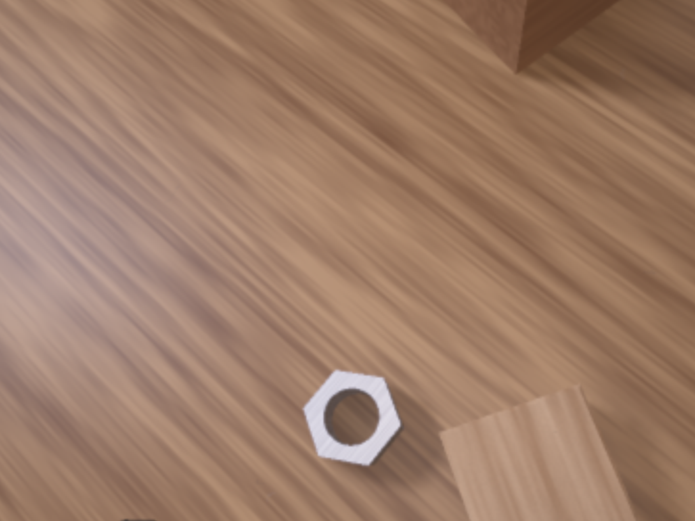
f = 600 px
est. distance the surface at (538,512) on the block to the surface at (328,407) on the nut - 0.07 m
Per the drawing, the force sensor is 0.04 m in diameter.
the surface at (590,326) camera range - 0.18 m
